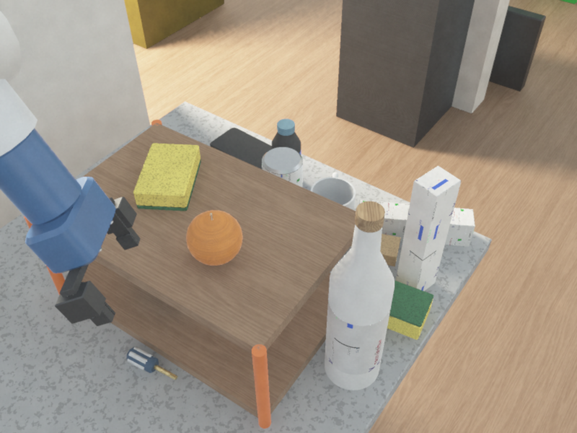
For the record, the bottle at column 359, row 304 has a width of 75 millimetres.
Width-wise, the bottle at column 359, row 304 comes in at 75 millimetres.
